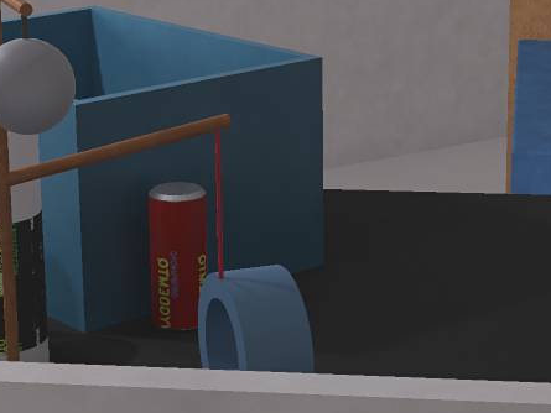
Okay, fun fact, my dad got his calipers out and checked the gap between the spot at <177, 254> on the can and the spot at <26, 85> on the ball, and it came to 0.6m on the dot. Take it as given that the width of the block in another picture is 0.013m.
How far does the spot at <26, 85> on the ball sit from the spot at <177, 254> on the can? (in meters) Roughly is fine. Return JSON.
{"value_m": 0.6}
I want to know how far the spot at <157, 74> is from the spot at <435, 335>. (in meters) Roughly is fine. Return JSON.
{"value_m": 0.47}
